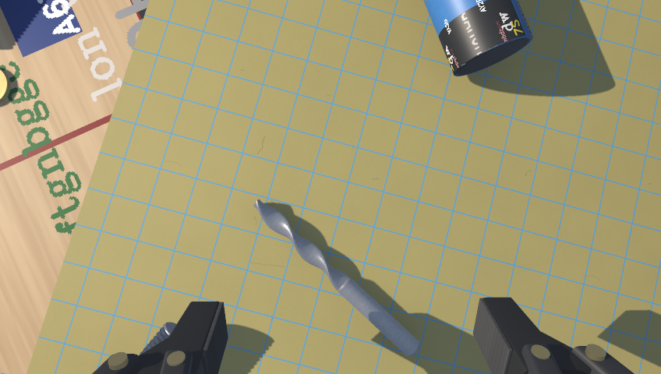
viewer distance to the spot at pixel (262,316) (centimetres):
17
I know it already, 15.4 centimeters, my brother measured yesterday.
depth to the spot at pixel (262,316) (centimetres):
15.4
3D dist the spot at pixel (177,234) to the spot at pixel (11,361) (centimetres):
7.8
